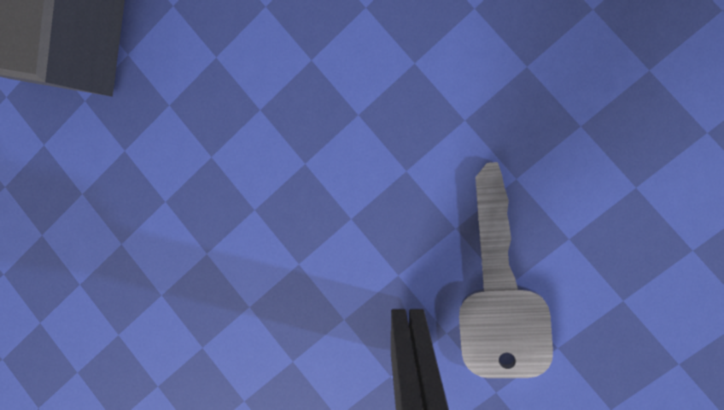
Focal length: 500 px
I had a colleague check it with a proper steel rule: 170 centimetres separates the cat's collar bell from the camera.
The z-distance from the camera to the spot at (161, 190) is 13.7 centimetres.
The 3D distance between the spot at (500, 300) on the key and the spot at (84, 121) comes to 12.1 centimetres.
